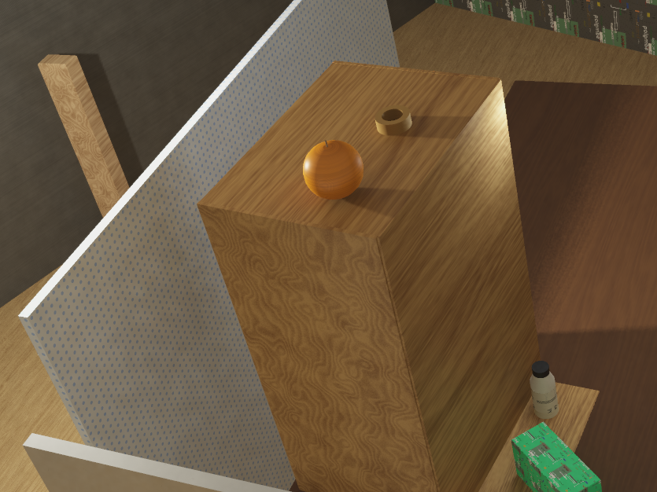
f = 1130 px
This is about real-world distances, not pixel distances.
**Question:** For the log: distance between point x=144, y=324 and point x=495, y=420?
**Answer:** 0.68 meters

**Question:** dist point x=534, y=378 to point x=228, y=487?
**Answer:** 0.85 meters

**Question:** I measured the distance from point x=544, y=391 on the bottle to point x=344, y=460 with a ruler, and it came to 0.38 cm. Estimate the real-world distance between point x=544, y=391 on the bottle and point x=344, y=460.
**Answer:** About 0.38 meters, going by the photo. Is 0.38 cm a typo?

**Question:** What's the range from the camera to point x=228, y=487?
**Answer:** 1.26 meters

